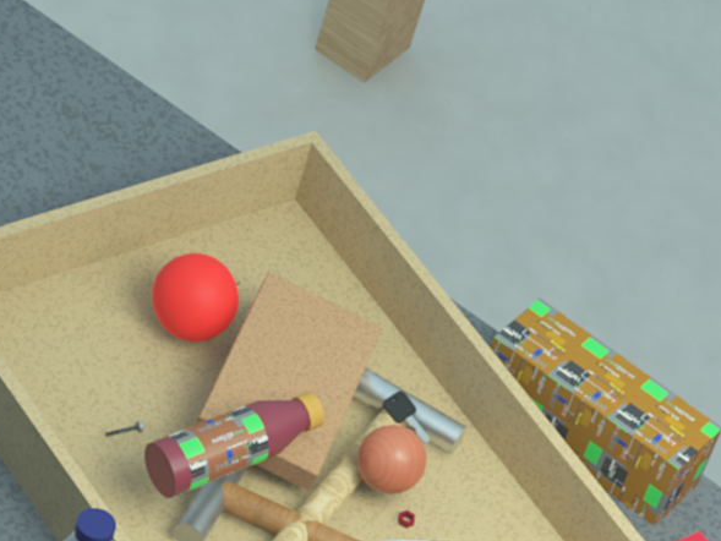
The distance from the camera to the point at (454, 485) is 3.05 m.
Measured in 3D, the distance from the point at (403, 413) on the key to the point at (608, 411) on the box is 0.17 m.
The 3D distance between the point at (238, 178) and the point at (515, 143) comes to 1.63 m.
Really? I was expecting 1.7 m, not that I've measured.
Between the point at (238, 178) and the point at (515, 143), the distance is 1.63 m.
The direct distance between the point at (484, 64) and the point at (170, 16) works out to 0.42 m.
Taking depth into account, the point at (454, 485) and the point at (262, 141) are 1.66 m apart.
